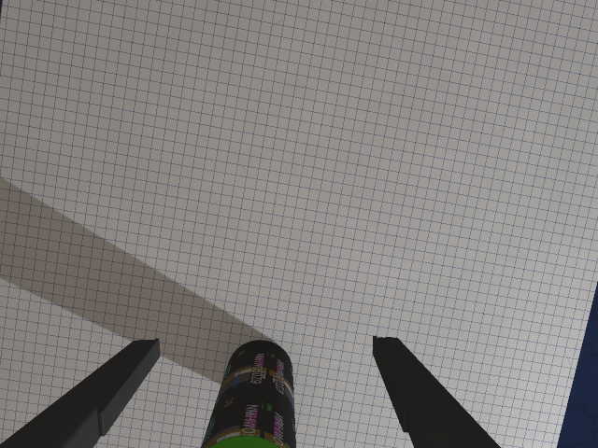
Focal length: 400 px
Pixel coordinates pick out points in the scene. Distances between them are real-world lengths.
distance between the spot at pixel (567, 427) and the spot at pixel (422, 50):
140 cm
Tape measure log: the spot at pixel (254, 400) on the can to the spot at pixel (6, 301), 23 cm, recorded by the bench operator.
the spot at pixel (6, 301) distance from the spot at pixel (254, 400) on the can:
23 cm
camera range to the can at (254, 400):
23 cm
